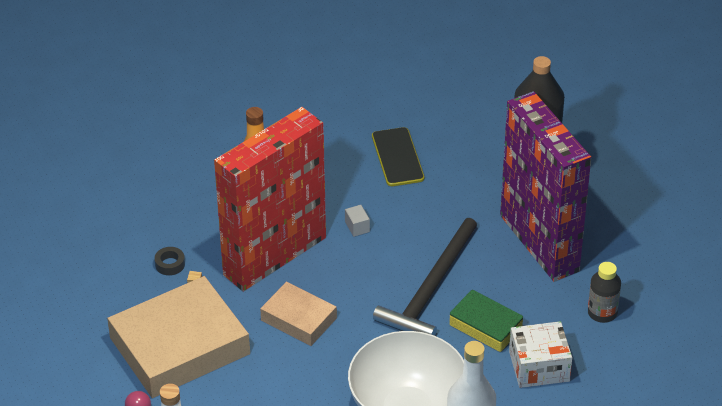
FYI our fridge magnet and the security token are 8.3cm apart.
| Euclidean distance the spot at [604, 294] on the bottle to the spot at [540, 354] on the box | 17cm |
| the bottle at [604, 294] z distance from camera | 344cm |
